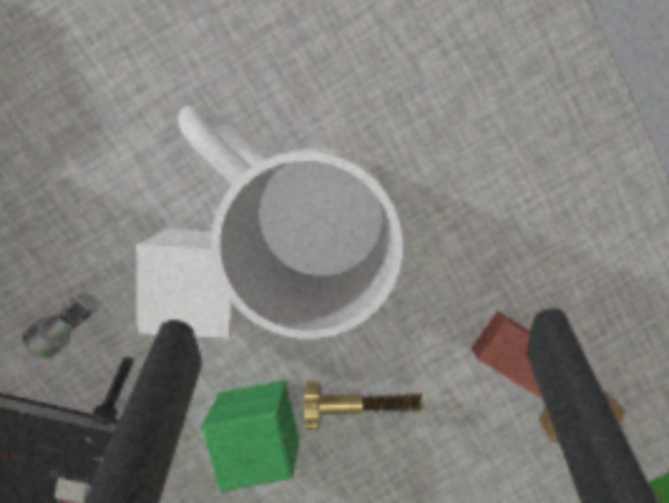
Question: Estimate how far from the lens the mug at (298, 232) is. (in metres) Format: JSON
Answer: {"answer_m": 0.261}

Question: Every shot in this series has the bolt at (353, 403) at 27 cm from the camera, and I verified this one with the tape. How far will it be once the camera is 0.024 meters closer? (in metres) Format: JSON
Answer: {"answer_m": 0.246}

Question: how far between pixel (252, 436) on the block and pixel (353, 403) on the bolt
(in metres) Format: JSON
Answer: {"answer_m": 0.052}

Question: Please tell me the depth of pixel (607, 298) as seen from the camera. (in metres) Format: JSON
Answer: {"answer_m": 0.27}

